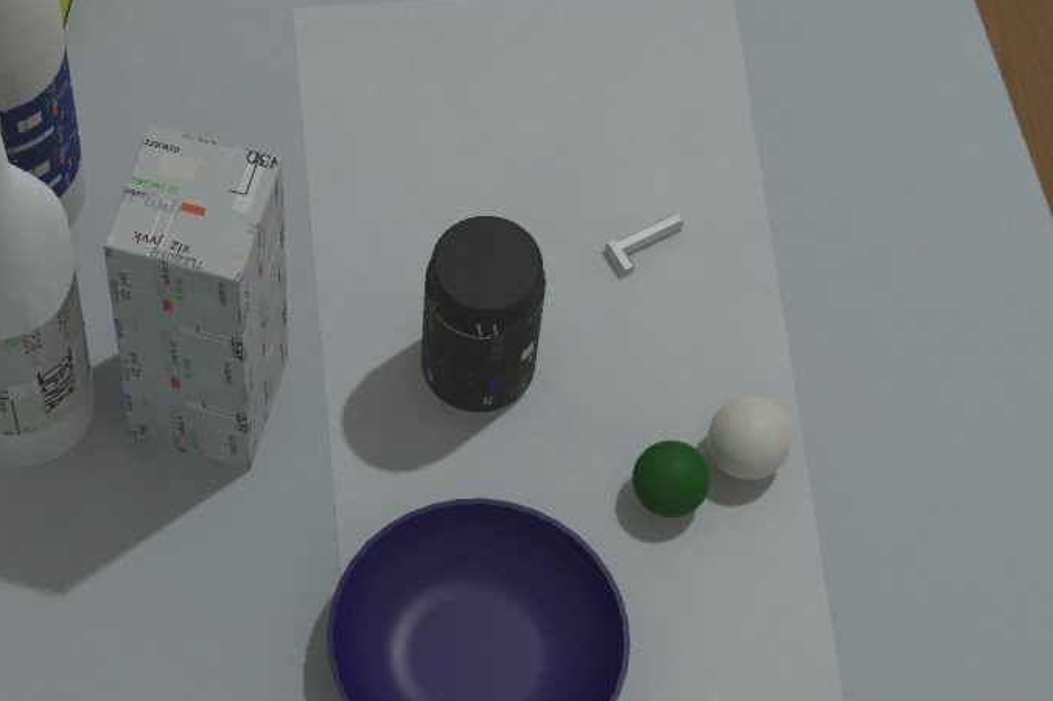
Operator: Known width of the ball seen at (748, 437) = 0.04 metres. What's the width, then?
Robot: 0.04 metres
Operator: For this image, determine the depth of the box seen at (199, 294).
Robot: 1.45 metres
